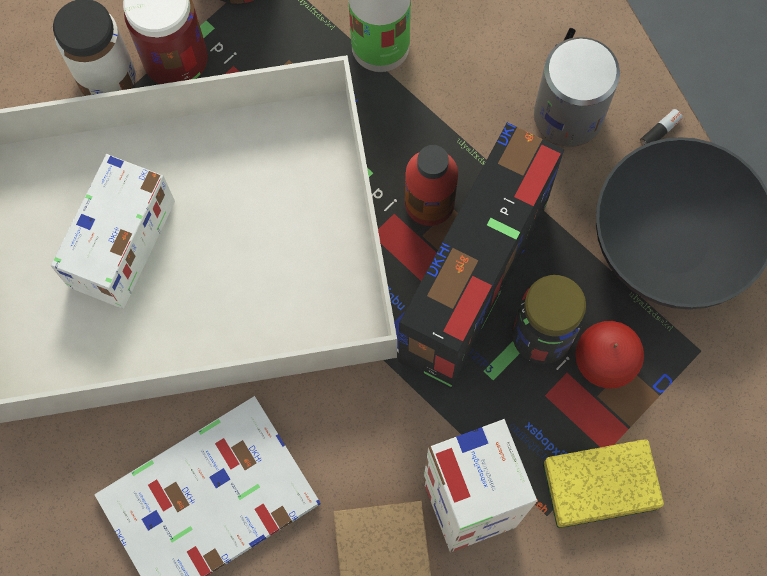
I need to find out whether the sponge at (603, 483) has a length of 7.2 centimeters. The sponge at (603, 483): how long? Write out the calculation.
Depth: about 124.7 cm
Endpoints: (549, 493), (656, 473)
Span in the image = sqrt((656 - 549)^2 + (493 - 473)^2) = 109 px
Focal length: about 1310 px
Physical span = depth * span in the image / focal length = 124.7 * 109 / 1310 = 10.4 cm
